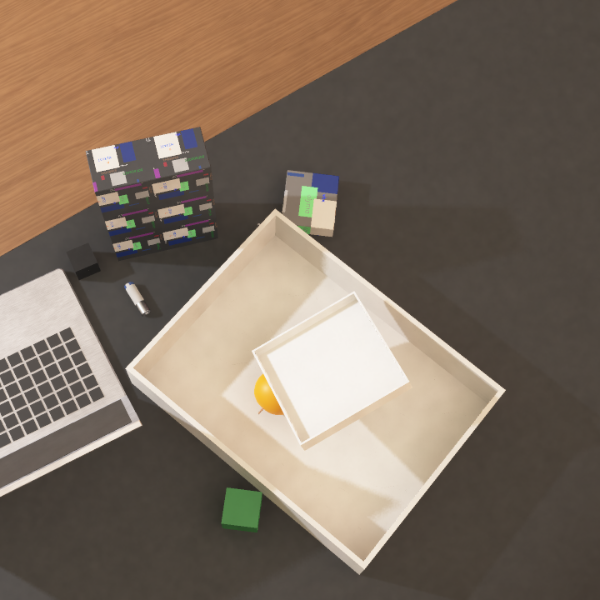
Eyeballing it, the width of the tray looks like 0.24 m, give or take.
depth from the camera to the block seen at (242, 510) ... 1.38 m
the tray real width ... 0.16 m
